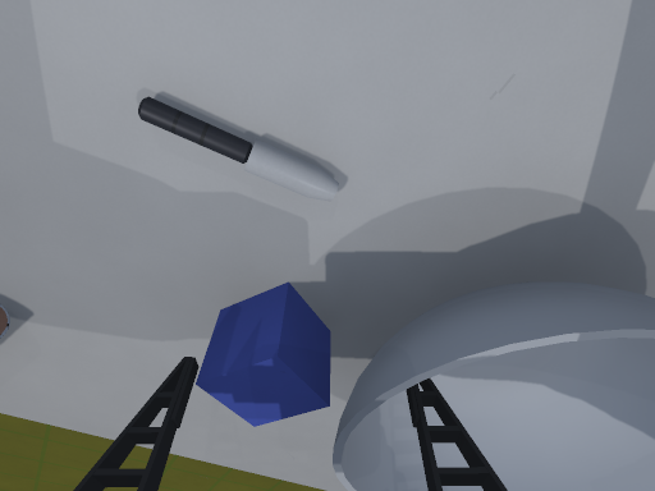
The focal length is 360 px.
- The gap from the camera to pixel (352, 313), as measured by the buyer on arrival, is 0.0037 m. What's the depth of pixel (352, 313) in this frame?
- That 0.0037 m doesn't fit this picture. I'd estimate 0.15 m.
